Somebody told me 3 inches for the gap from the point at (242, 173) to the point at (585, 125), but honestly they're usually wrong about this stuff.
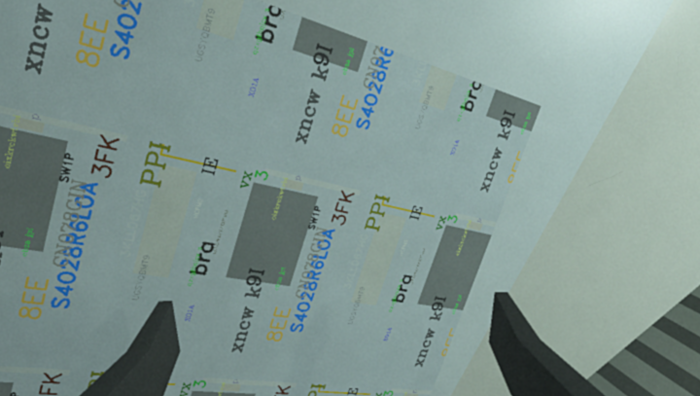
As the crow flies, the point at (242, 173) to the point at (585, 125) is 8 inches.
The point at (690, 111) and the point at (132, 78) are 13 inches apart.
